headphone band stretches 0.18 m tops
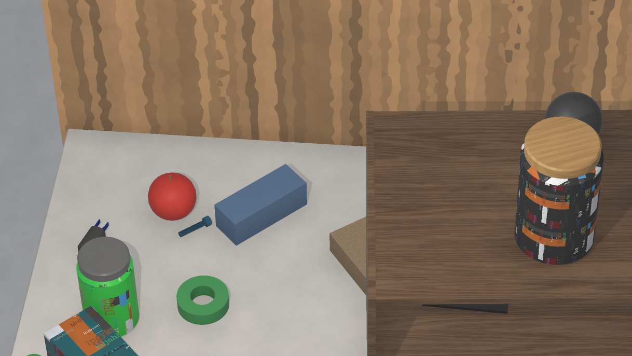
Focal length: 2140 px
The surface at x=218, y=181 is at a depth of 2.9 m.
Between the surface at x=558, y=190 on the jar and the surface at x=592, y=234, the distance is 0.1 m.
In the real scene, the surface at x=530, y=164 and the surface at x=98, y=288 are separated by 0.6 m, point to point.
